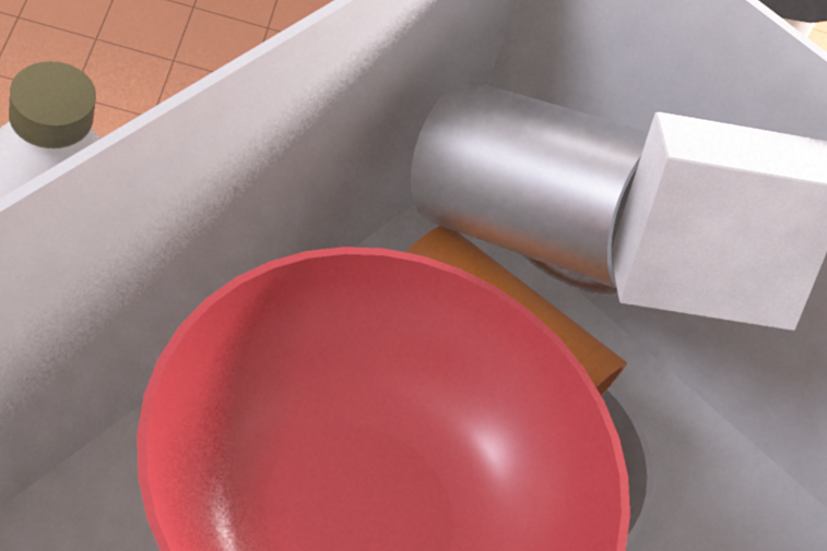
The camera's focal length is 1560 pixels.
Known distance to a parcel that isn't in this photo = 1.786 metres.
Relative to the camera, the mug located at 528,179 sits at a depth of 0.635 metres.
